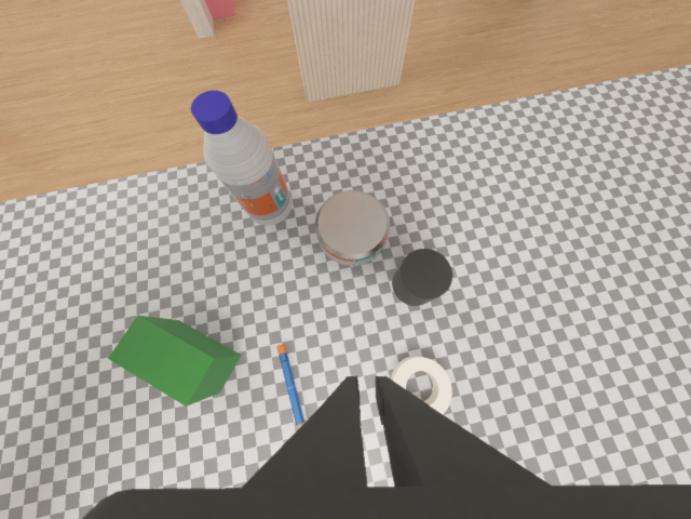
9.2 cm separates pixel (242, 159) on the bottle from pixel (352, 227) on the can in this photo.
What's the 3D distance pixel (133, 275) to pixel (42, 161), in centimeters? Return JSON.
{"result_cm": 137}

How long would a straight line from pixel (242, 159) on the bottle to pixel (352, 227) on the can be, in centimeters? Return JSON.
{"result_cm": 9.2}

